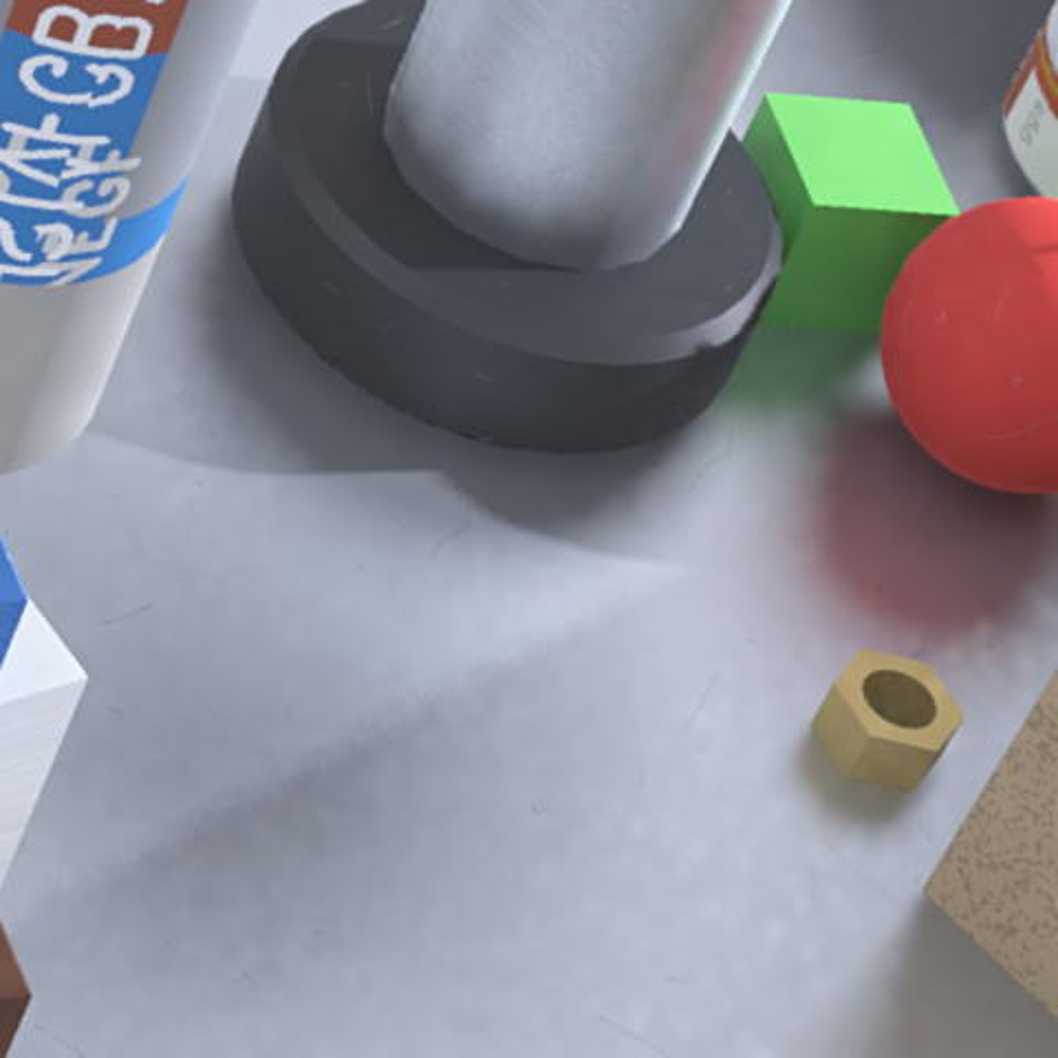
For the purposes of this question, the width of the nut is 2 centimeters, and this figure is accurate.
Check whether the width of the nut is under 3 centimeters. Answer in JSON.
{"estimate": true}

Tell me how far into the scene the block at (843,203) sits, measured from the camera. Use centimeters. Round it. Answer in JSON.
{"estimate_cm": 87}

